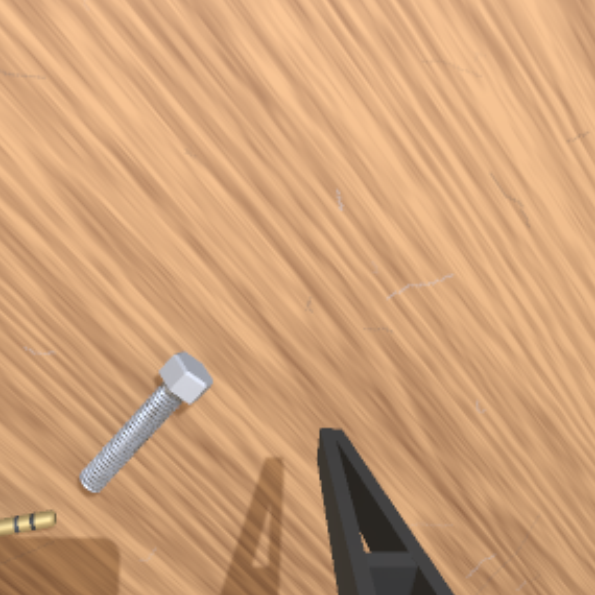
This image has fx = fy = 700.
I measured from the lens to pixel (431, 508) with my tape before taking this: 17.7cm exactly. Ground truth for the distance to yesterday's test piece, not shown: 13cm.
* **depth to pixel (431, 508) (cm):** 17.7
